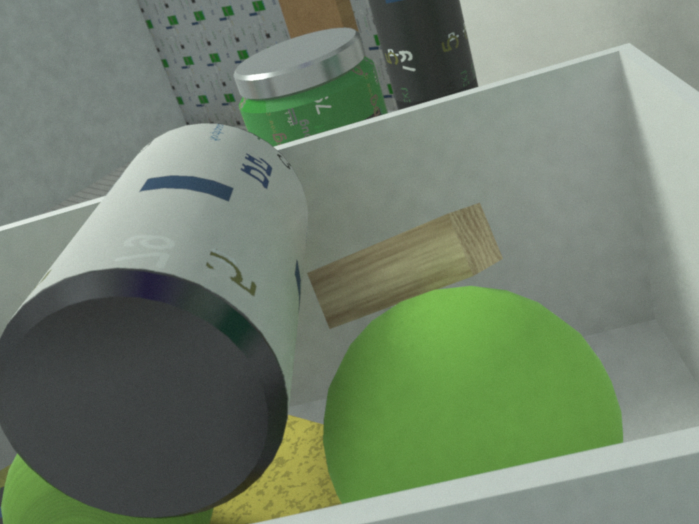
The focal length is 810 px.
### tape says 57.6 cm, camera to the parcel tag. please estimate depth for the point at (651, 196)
29.8 cm

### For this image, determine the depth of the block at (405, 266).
22.3 cm

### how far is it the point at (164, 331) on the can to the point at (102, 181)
408.9 cm

